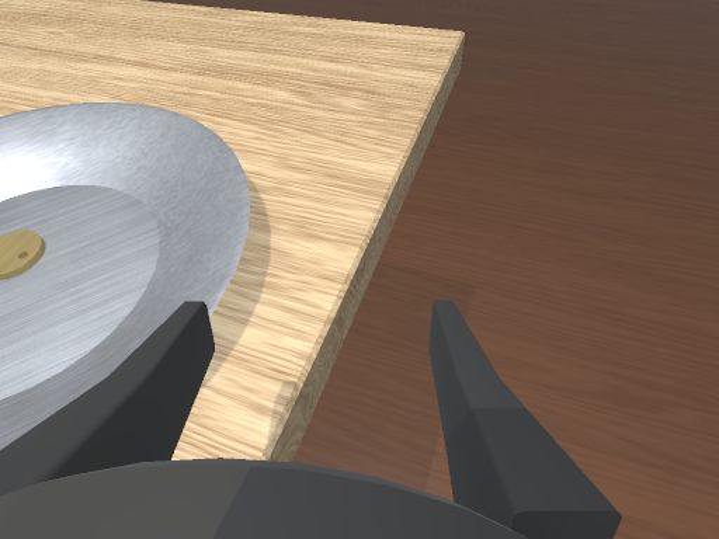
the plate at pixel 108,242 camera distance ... 19 cm
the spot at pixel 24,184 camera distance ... 21.6 cm
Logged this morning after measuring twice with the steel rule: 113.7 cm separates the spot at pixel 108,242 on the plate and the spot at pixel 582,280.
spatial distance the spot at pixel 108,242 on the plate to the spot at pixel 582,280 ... 113.7 cm
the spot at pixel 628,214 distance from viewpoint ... 124.1 cm
